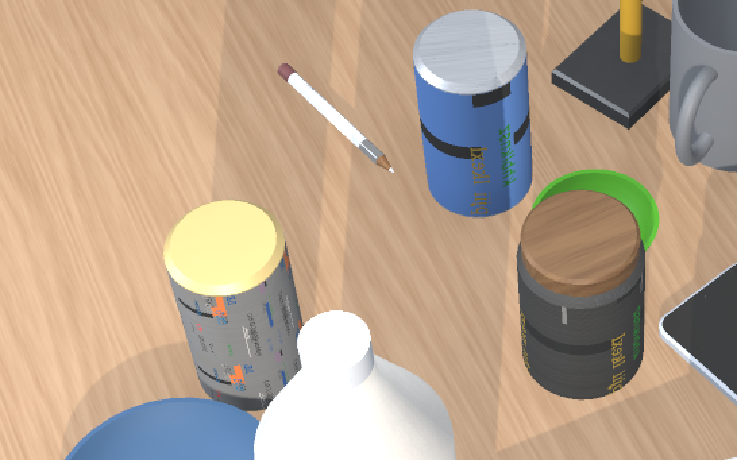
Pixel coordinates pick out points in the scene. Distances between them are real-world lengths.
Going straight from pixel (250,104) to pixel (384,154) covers 10.2 centimeters.
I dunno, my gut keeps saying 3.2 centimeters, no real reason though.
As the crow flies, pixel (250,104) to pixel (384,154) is 10.2 centimeters.
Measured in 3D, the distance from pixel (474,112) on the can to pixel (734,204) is 18.5 centimeters.
